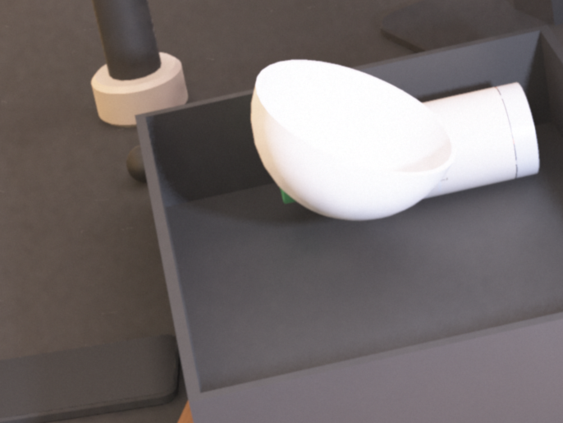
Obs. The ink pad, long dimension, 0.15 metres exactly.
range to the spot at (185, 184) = 1.5 metres.
